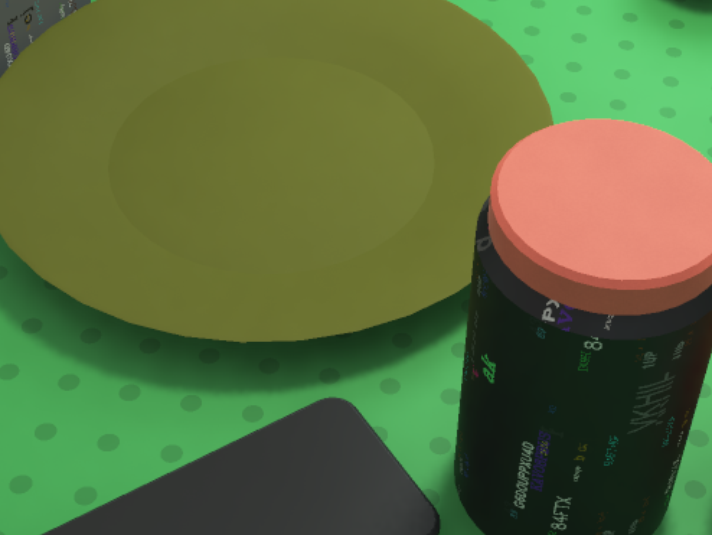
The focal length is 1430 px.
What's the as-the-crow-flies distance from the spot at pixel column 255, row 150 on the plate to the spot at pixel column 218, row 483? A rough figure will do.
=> 7 inches
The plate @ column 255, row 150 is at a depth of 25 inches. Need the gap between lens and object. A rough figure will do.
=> 25 inches
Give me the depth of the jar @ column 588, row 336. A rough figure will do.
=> 16 inches
